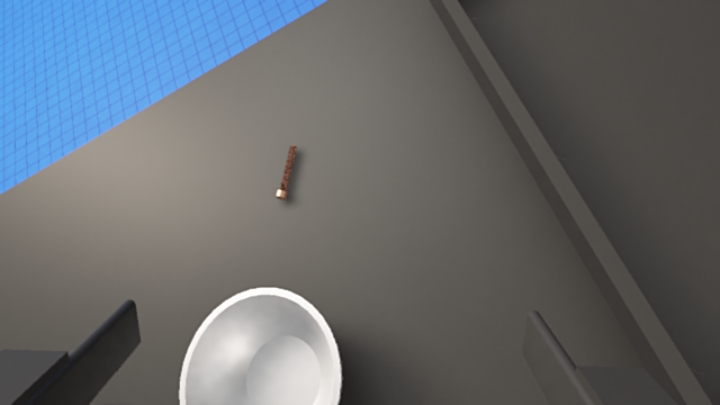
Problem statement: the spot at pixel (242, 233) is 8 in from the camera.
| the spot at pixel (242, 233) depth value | 8 in |
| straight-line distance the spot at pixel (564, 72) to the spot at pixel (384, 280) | 4.3 in |
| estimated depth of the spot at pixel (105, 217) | 9.2 in |
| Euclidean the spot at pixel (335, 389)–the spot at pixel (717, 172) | 5.7 in |
